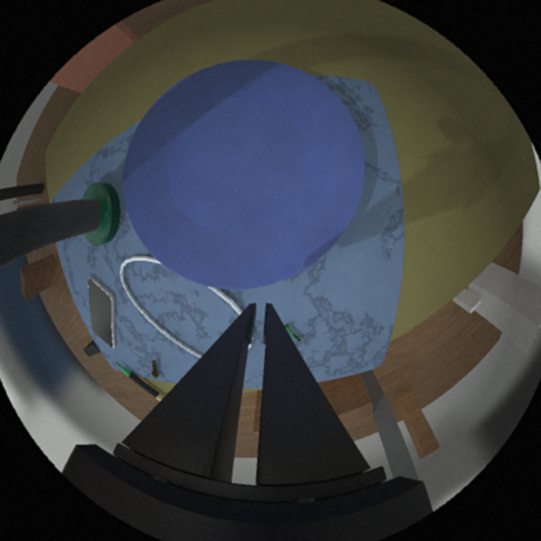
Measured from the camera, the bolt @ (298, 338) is 217mm away.
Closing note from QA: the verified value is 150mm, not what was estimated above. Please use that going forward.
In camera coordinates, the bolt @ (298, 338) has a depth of 150mm.
